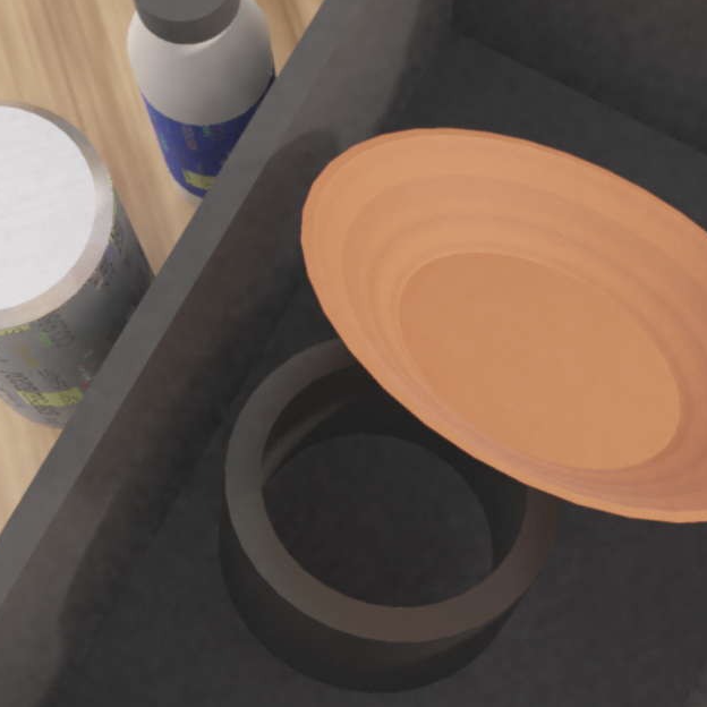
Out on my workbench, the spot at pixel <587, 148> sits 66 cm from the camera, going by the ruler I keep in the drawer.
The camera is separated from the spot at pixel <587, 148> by 66 cm.
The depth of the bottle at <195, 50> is 52.7 cm.
